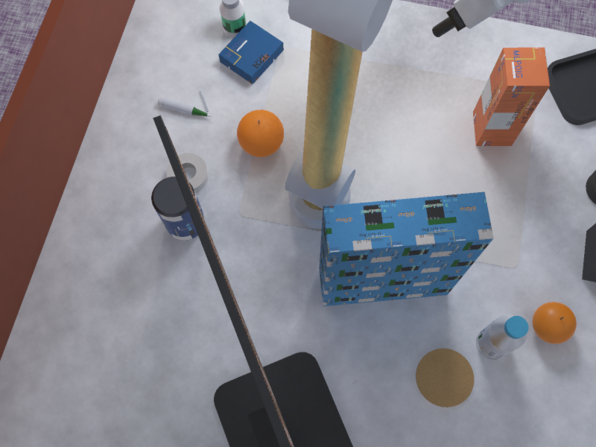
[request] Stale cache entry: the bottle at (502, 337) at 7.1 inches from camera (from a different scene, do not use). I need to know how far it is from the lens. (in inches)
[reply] 38.8 inches
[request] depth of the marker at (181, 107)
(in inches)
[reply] 48.1 inches
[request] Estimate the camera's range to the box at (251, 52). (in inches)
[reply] 48.9 inches
